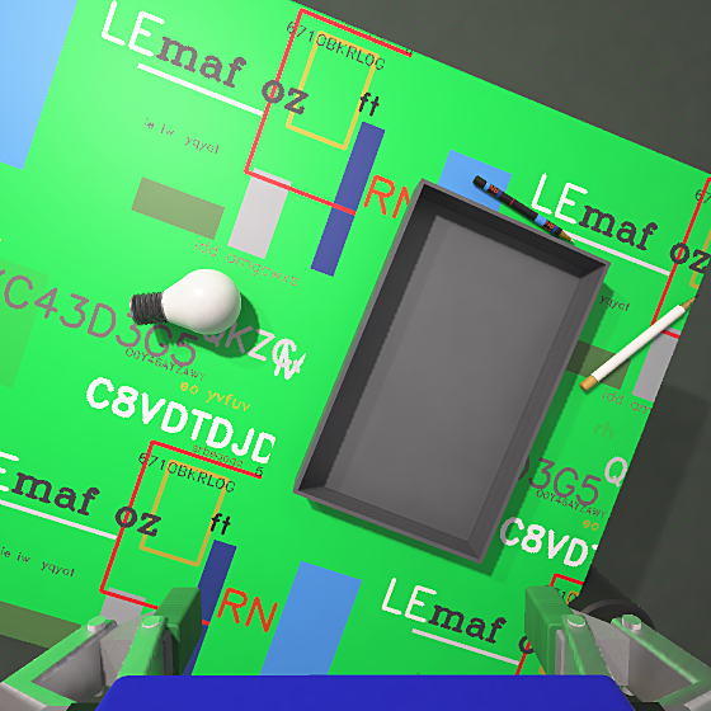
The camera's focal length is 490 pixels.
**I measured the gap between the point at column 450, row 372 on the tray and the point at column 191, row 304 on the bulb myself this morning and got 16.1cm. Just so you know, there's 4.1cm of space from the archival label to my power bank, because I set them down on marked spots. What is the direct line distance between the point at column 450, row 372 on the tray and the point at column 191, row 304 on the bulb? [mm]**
161mm

